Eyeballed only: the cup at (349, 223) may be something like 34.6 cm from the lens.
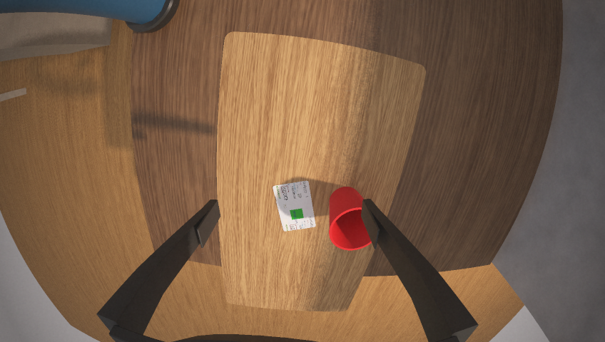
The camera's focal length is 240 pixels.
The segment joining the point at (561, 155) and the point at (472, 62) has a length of 35.3 cm.
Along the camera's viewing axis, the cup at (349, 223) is 35.1 cm out.
